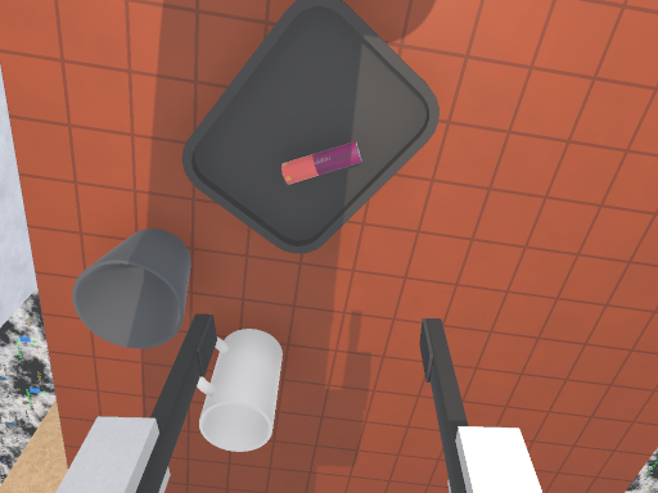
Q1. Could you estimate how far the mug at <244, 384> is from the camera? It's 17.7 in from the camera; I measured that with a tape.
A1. 17.7 in

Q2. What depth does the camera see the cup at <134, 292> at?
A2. About 18.4 in

